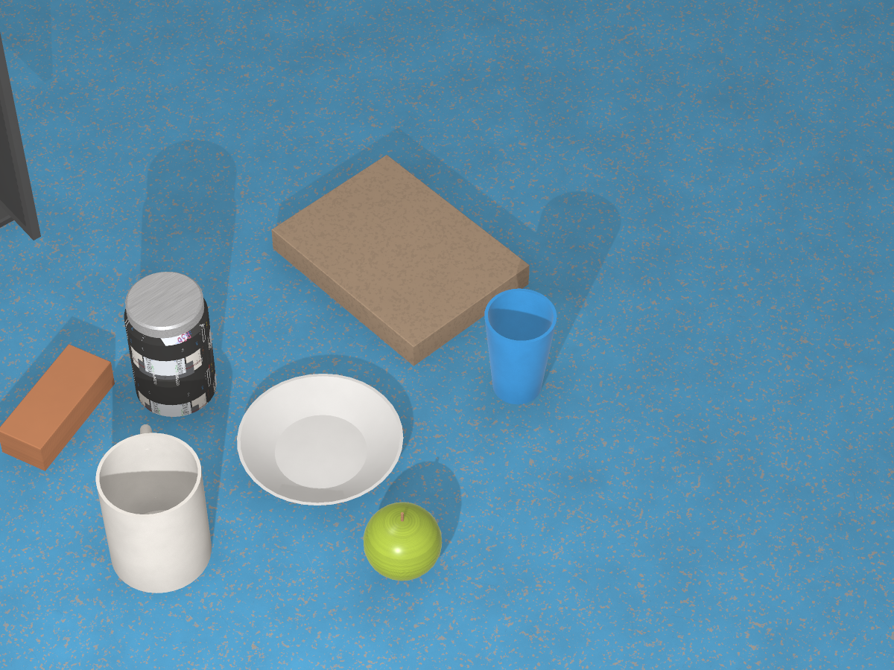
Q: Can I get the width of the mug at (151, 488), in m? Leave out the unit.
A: 0.09
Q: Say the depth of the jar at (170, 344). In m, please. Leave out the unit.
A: 1.9
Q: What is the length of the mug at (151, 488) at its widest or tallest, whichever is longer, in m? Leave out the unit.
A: 0.14
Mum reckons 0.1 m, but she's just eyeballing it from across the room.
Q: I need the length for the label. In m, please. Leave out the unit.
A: 0.14
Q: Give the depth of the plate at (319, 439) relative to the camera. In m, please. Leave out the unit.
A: 1.97
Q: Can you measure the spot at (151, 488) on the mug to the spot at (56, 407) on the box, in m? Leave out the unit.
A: 0.13
